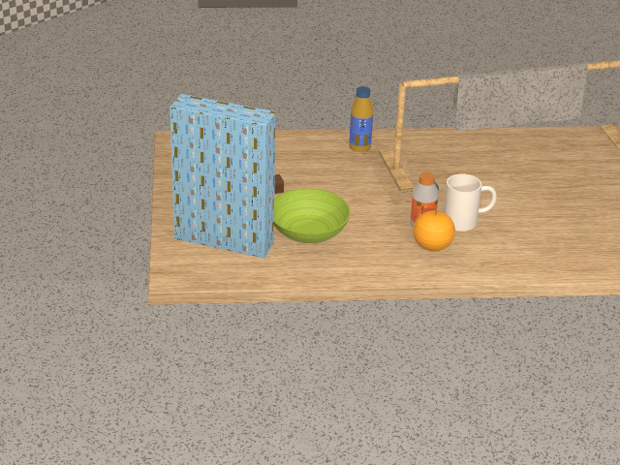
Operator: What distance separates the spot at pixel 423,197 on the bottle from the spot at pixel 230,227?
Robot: ~1.3 ft
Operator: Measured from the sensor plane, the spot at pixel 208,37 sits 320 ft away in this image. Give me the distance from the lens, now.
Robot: It looks closer to 17 ft, so I'd double-check that 320 ft.
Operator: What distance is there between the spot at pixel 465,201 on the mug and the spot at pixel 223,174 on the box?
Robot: 1.6 ft or so.
